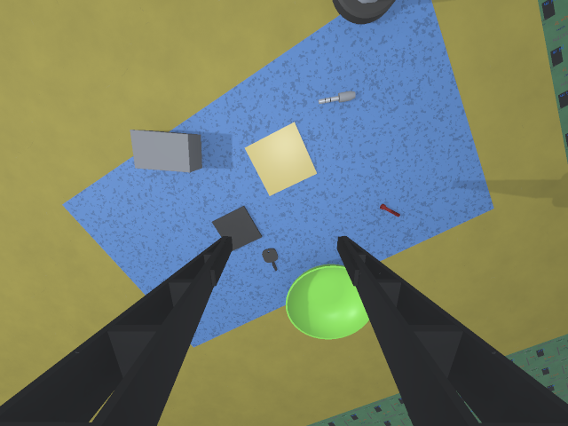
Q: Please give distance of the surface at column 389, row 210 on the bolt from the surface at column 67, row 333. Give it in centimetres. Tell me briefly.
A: Roughly 71.1 cm.
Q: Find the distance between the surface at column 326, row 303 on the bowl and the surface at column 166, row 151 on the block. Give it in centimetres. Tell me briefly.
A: Around 39.1 cm, point to point.
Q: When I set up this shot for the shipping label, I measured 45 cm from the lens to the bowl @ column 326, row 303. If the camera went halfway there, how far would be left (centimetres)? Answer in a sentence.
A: Going by the figure you gave, it's 22.5 cm.
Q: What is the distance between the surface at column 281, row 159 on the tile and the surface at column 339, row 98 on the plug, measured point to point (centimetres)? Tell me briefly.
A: Straight line: 12.1 cm.
